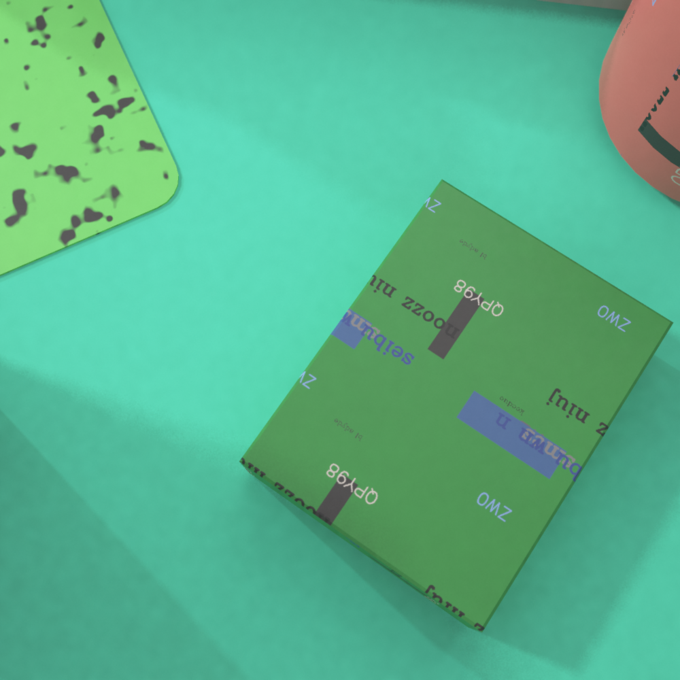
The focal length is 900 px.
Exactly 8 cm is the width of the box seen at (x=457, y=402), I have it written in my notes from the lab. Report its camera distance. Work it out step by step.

Real size: about 8.0 cm (your figure)
Edges: (335, 328), (577, 478)
Apparent size = sqrt((577 - 335)^2 + (478 - 328)^2) = 285 px
Distance from the camera = focal length * real size / apparent size = 900 * 8.0 / 285 = 25.3 cm
